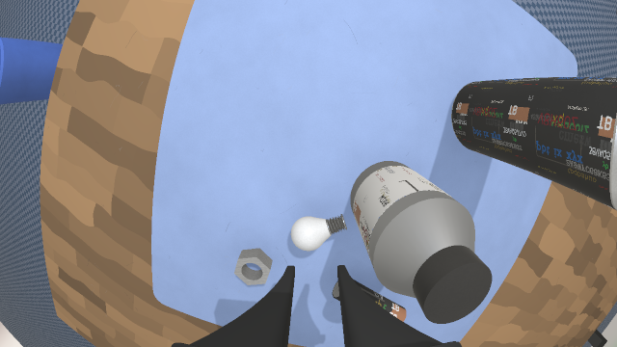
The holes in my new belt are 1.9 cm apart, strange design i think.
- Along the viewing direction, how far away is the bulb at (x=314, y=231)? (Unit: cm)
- ~16.8 cm
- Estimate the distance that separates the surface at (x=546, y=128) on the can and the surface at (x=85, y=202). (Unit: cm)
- ~34.7 cm
